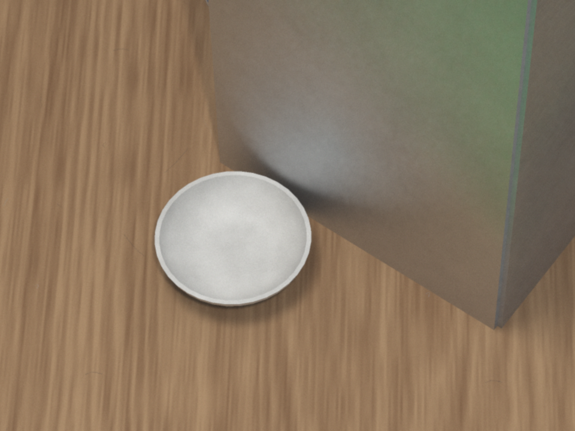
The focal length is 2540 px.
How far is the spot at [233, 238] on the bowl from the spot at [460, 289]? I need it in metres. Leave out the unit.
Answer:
0.16
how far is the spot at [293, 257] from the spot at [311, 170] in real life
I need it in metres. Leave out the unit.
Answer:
0.06
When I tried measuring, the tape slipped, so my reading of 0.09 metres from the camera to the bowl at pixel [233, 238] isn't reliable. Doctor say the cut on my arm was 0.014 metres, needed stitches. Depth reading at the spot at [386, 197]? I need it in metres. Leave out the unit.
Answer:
1.64
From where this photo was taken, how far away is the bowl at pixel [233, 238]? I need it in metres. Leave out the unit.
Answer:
1.71
